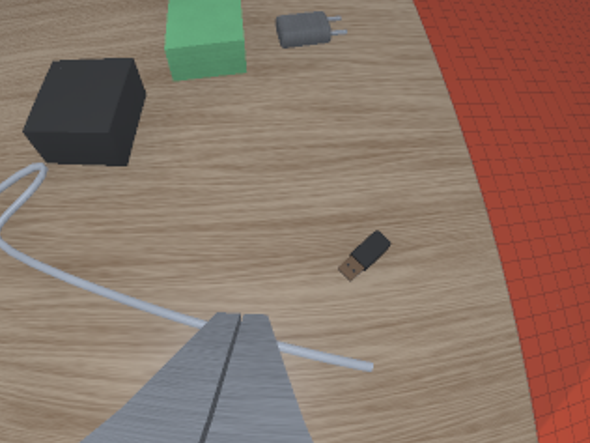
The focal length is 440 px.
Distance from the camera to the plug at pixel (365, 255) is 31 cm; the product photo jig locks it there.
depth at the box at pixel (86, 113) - 31 cm
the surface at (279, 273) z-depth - 32 cm
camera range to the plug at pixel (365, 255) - 31 cm
